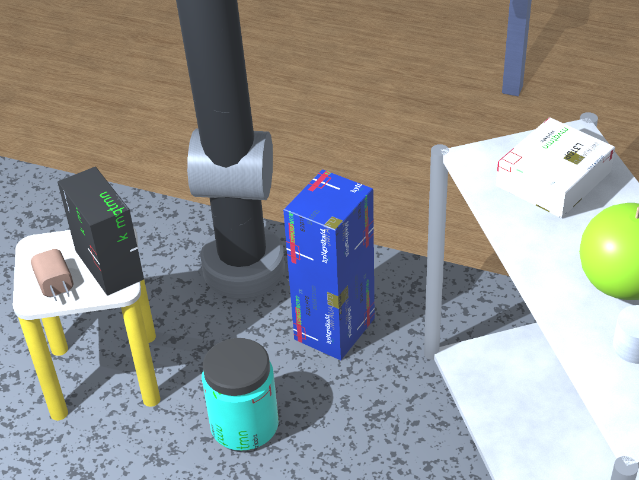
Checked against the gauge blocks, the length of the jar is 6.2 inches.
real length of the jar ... 6.2 inches
